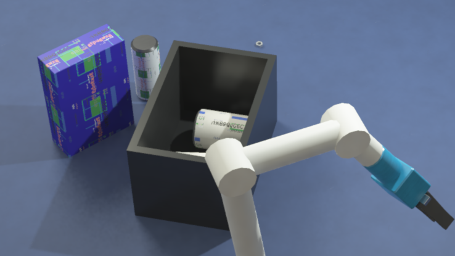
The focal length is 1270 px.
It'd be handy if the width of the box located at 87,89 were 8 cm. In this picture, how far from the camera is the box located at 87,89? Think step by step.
Actual size ≈ 16.0 cm
Endpoints: (45, 98), (129, 83)
Size in the image = √((129 − 45)² + (98 − 83)²) = 85 px
Distance from the camera = focal length × actual size / size in the image = 1270 × 16.0 / 85 = 239.1 cm
